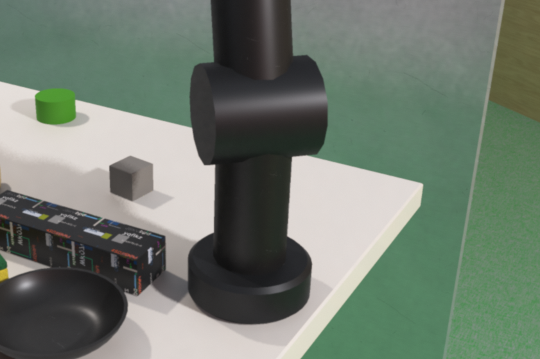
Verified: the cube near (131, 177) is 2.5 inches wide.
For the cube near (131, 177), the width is 2.5 inches.
